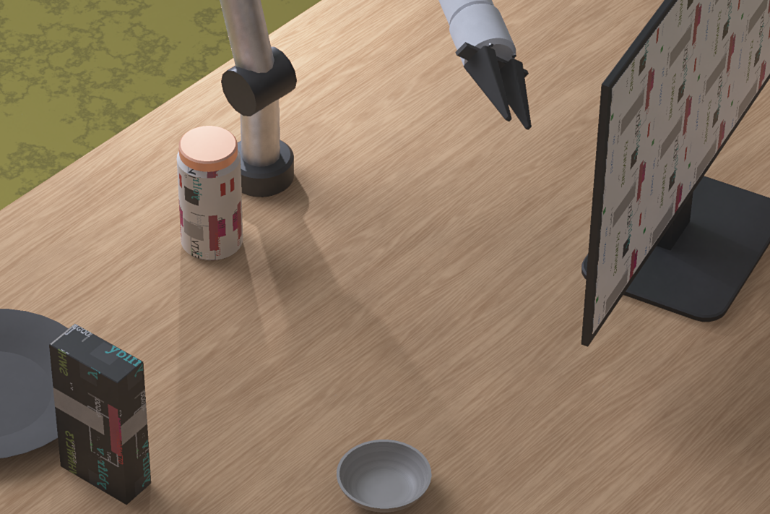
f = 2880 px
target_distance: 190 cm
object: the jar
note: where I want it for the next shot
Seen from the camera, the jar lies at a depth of 309 cm.
